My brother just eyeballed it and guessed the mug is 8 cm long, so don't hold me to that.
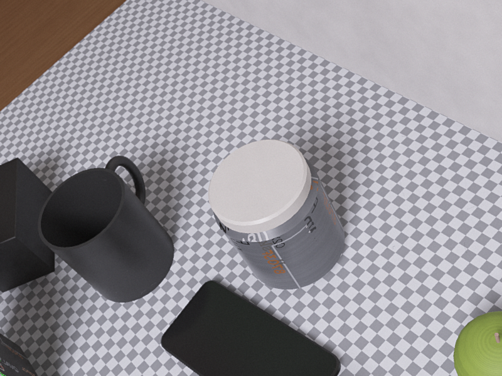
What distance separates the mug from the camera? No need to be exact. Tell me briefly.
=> About 62 cm from the camera.
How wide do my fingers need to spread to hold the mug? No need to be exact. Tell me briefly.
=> My estimate is 9 cm.
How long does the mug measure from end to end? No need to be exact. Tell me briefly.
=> around 13 cm
